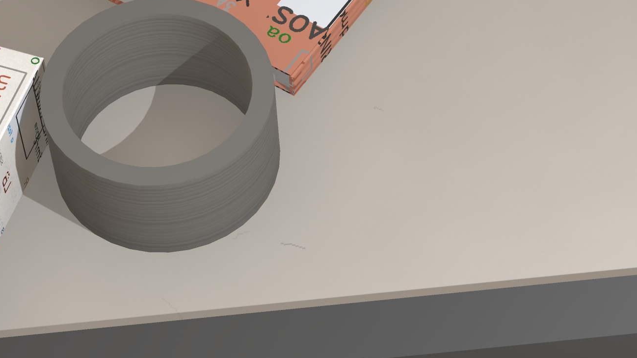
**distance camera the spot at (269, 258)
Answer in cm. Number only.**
92.8

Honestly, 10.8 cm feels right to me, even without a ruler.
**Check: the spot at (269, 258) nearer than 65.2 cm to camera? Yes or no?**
No.

